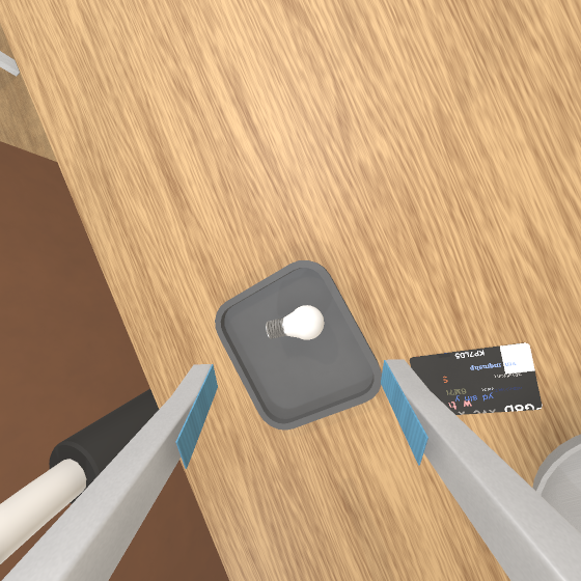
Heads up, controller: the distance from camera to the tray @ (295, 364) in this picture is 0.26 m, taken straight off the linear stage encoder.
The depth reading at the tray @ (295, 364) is 0.26 m.
